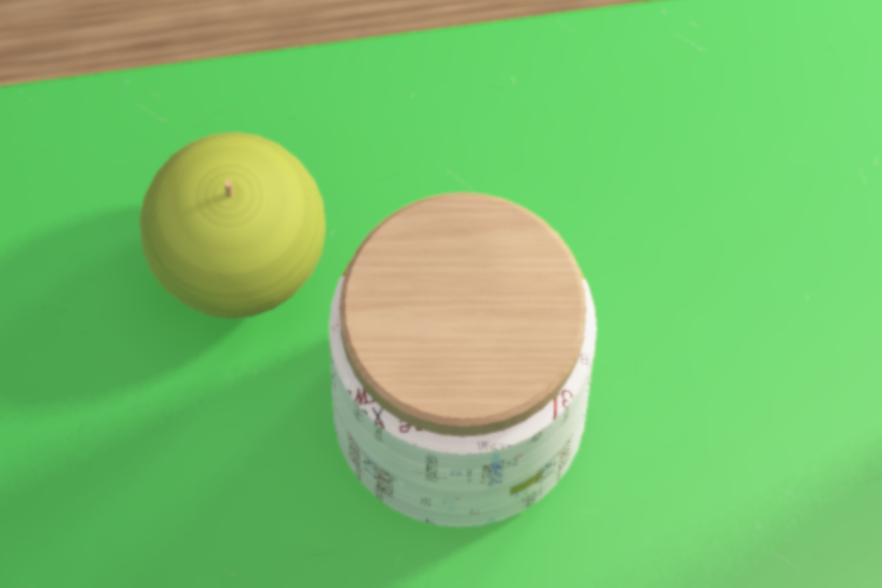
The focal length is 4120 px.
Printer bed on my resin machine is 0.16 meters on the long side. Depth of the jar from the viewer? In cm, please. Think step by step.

Actual size ≈ 8.4 cm
Edges: (331, 359), (591, 359)
Size in the image = 591 − 331 = 260 px
Depth = focal length × actual size ÷ size in the image = 4120 × 8.4 ÷ 260 = 133.1 cm
